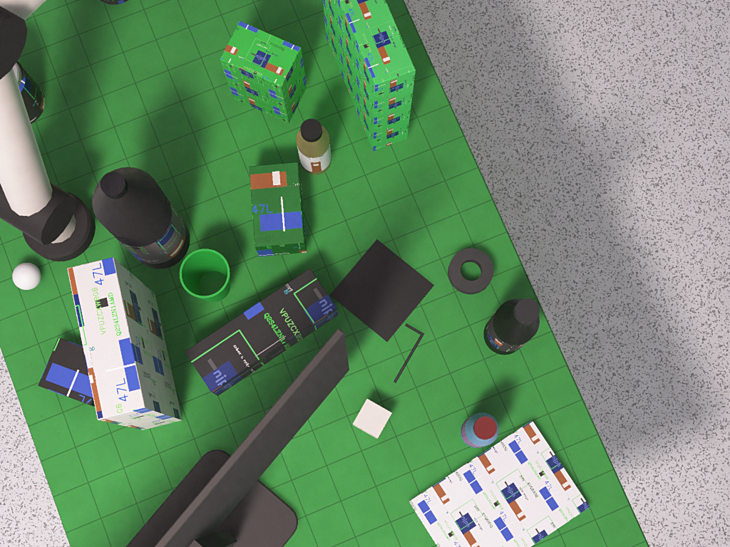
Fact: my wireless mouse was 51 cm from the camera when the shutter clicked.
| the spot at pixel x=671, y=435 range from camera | 220.7 cm |
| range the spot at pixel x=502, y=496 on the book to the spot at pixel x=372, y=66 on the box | 62.6 cm |
